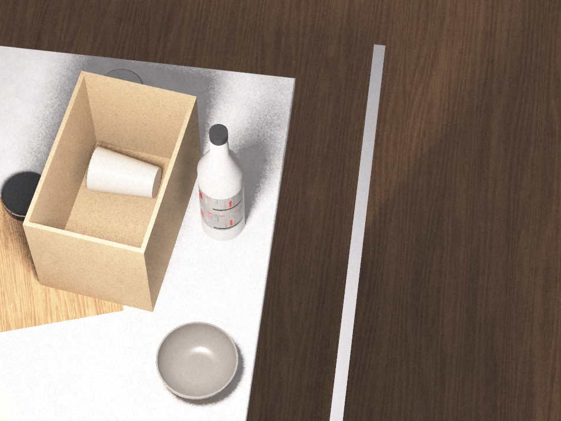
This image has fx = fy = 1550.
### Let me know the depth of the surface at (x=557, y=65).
Roughly 3.71 m

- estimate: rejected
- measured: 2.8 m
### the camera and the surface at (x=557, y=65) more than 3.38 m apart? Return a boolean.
False

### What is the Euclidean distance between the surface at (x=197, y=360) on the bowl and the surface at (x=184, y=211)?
Roughly 0.21 m

